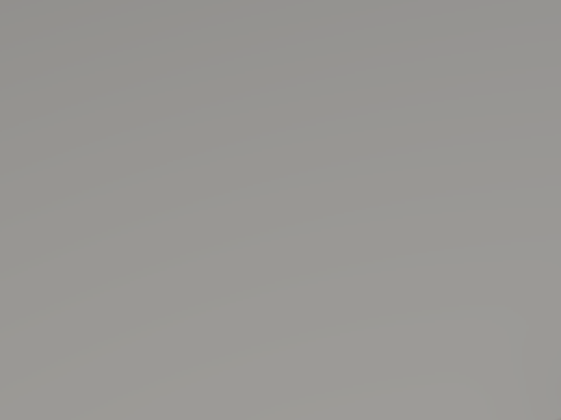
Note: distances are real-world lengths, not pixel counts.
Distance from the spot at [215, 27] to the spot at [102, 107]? 0.046 m
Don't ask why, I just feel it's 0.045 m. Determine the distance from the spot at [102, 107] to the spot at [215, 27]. 0.046 m
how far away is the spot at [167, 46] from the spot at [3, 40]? 0.054 m
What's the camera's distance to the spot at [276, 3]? 0.303 m
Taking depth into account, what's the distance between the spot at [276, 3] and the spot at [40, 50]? 0.075 m
